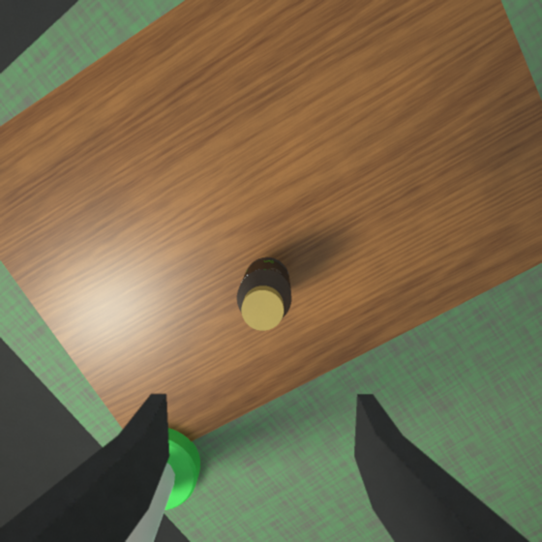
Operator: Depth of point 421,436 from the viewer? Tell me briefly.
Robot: The camera is 39.3 centimetres from point 421,436.
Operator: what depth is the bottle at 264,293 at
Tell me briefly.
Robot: Around 26.1 centimetres.
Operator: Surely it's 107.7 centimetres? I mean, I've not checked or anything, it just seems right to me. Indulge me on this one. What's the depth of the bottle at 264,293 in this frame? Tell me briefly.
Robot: Around 26.1 centimetres.
